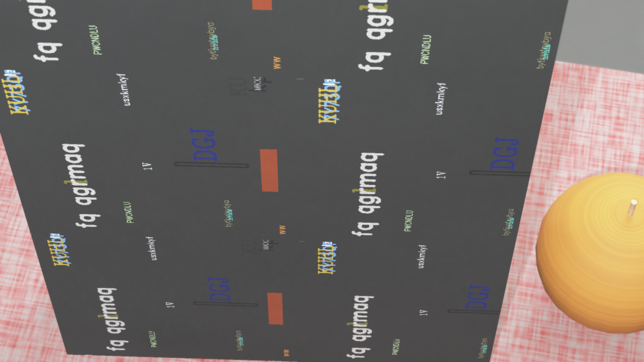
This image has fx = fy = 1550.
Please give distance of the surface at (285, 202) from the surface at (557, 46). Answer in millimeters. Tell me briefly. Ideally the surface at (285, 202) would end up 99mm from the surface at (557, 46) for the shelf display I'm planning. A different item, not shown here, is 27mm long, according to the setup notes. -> Taking depth into account, the surface at (285, 202) and the surface at (557, 46) are 138mm apart.
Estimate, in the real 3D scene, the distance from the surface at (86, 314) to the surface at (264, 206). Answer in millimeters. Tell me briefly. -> A straight line from the surface at (86, 314) to the surface at (264, 206) would be 126mm long.
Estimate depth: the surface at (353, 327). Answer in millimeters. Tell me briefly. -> Along the camera's viewing axis, the surface at (353, 327) is 686mm out.
